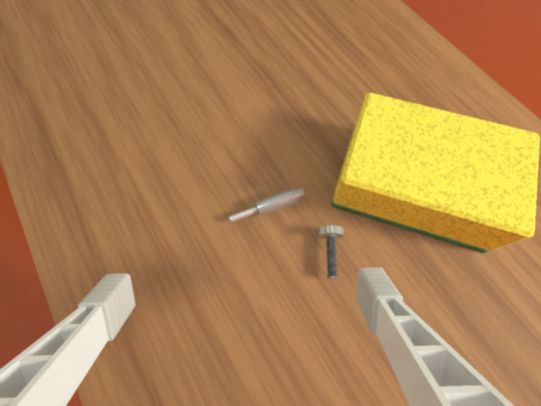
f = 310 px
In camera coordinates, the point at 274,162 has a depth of 20.3 cm.
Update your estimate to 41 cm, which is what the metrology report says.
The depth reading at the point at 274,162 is 41 cm.
